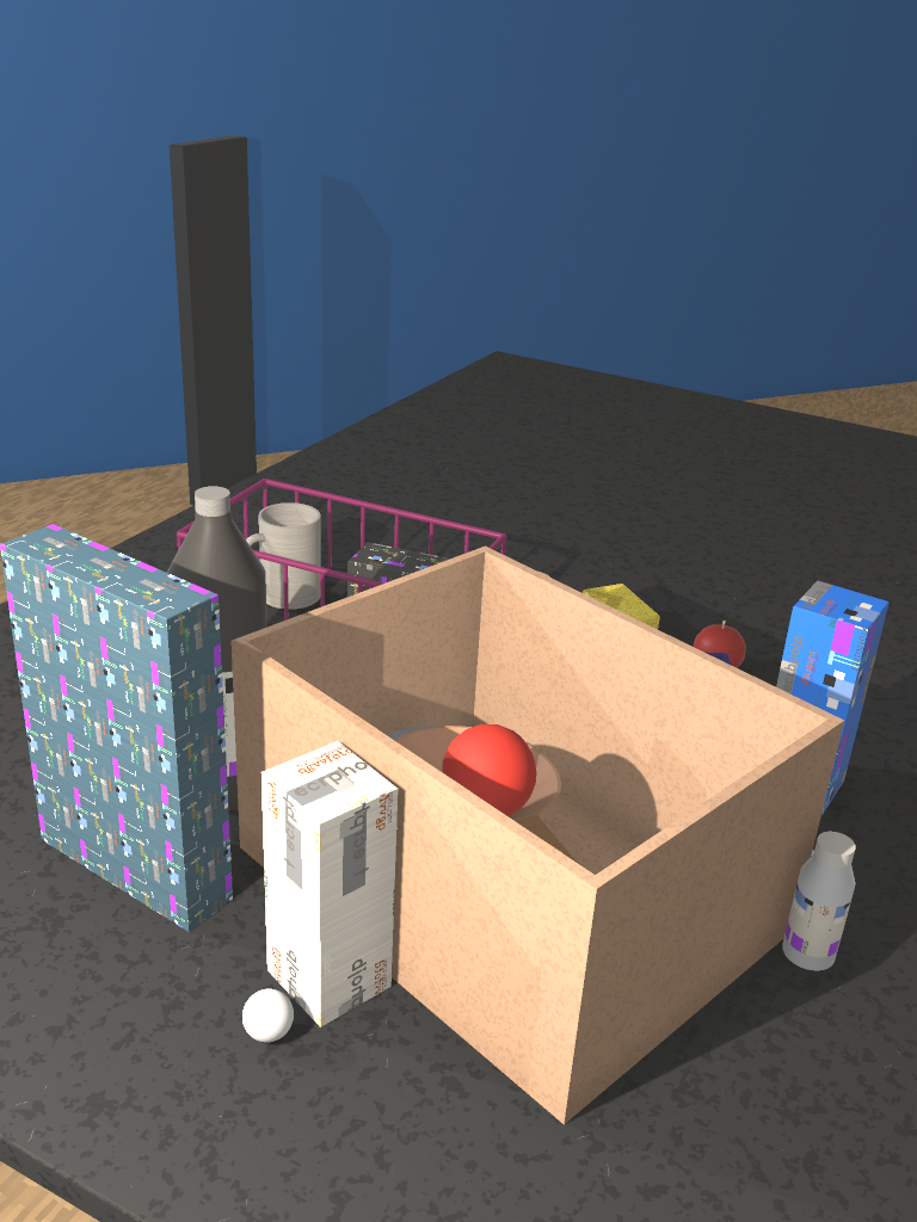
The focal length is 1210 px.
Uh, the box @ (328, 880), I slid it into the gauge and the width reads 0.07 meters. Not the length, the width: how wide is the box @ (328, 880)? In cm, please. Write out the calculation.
Physical size ≈ 7.0 cm, as given
So the width is 7.0 cm.
